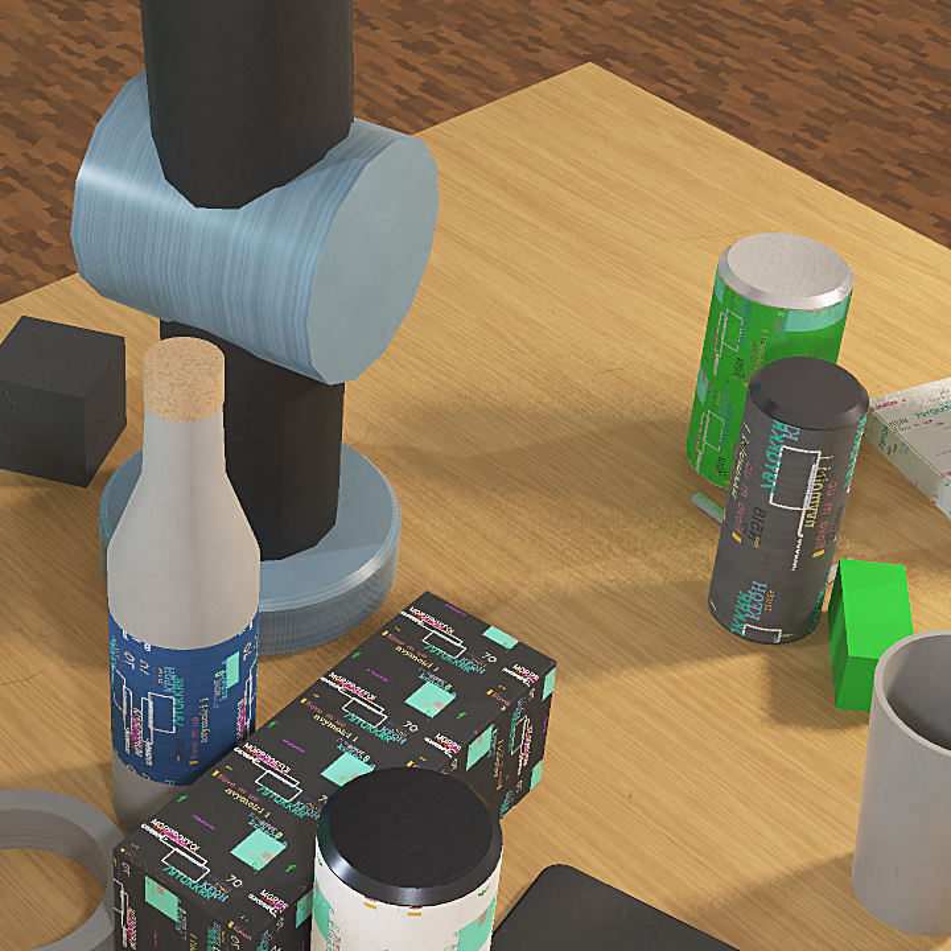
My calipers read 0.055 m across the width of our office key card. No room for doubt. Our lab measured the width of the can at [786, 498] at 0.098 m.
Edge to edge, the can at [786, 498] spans 0.098 m.
